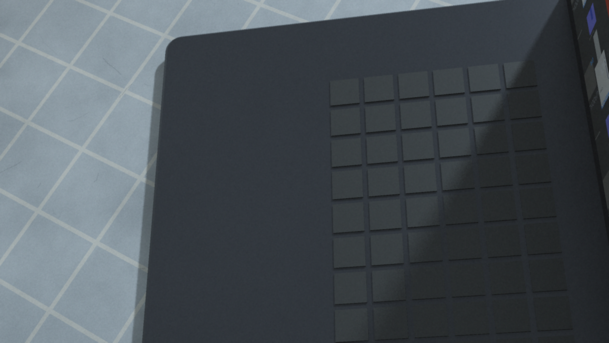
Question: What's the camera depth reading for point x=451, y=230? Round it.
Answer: 0.44 metres

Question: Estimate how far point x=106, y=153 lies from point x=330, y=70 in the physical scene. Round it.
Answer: 0.14 metres

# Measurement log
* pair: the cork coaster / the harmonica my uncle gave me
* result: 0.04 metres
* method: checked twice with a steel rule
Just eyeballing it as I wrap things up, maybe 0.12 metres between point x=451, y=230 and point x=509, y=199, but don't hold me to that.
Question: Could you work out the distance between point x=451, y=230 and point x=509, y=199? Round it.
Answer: 0.03 metres

